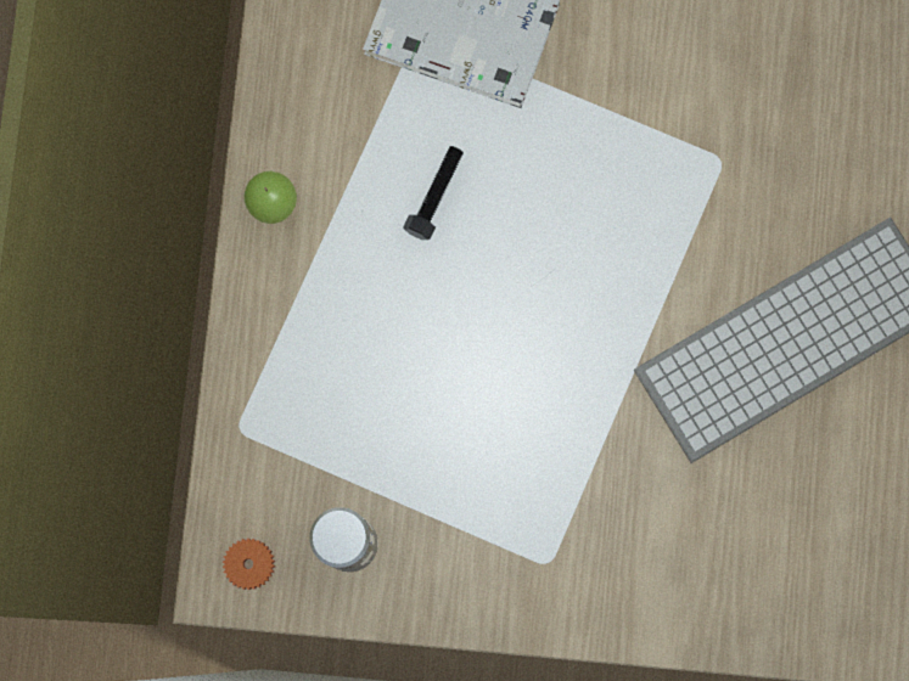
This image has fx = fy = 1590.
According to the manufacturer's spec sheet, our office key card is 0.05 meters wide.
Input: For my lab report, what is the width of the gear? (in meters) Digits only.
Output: 0.06
